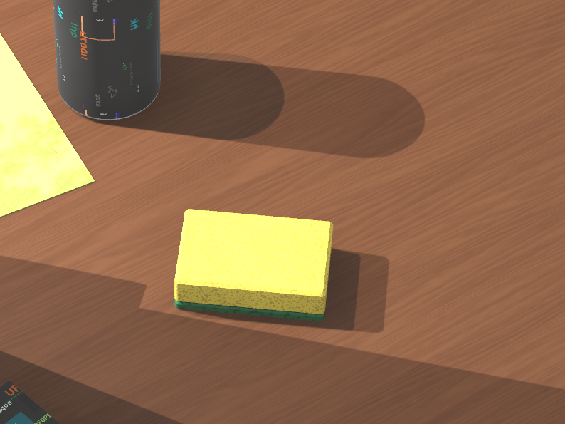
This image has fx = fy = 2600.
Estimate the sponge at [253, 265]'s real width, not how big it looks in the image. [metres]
~0.06 metres
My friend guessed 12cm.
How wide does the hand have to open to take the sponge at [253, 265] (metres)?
~0.06 metres
